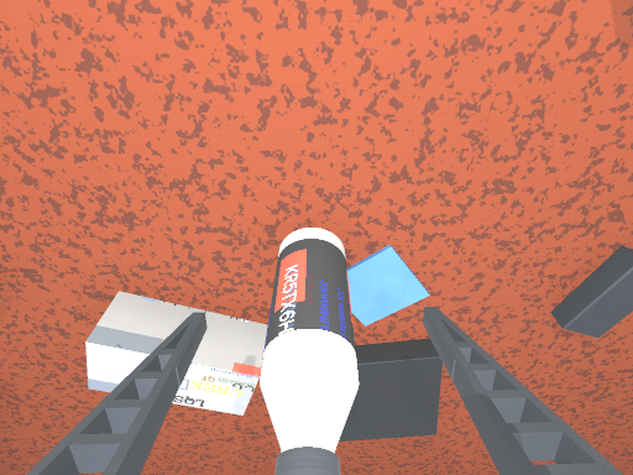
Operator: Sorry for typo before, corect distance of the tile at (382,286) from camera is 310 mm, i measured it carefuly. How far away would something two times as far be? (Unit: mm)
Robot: 620 mm
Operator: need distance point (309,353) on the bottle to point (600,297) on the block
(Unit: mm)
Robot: 266 mm
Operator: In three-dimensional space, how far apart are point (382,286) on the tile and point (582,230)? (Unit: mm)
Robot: 165 mm
